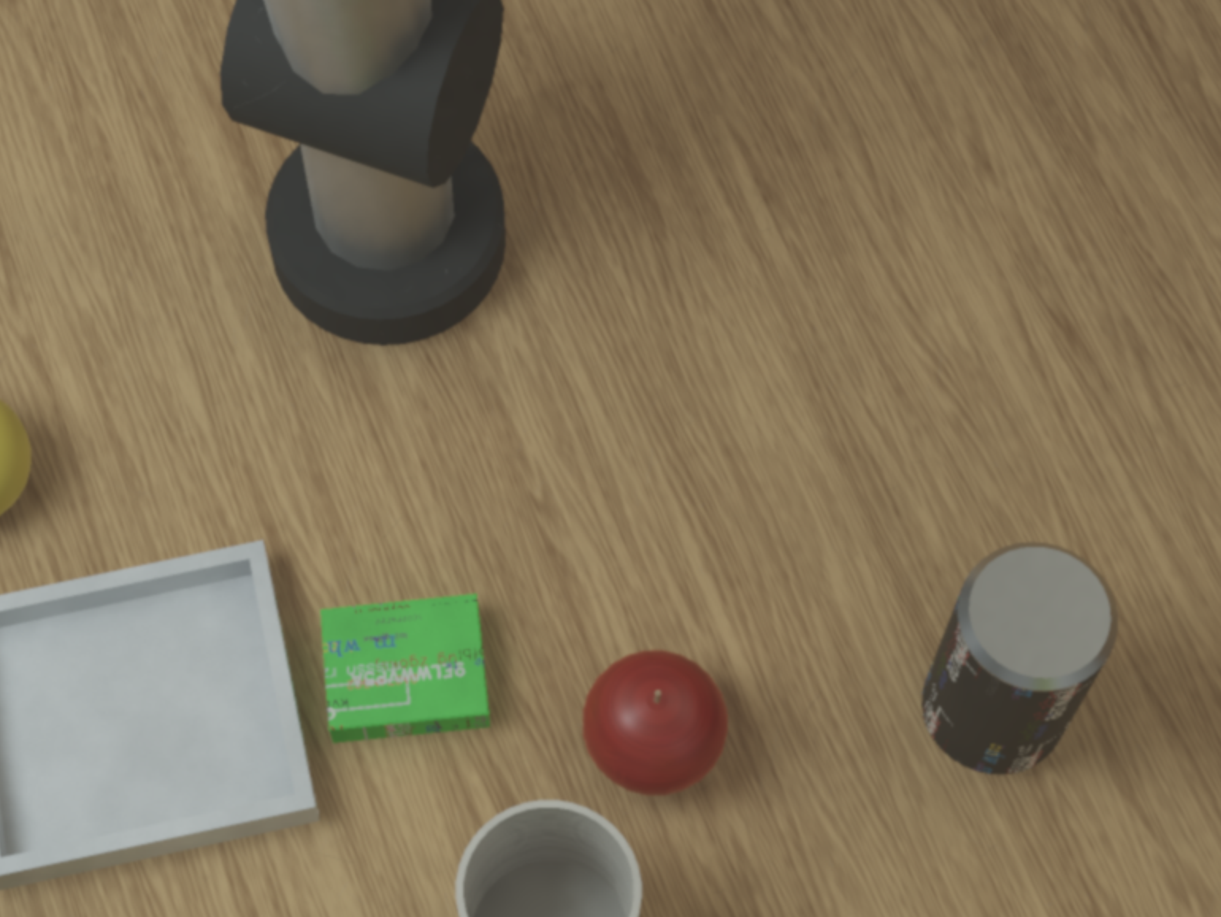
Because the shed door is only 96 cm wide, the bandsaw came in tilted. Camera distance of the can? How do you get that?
Actual size ≈ 6.3 cm
Opposite edges: (945, 629), (1089, 687)
Size in pixels = √((1089 - 945)² + (687 - 629)²) = 155 px
Focal length ≈ 2470 px
Distance from the camera = focal length · actual size / size in pixels = 2470 · 6.3 / 155 = 100.4 cm
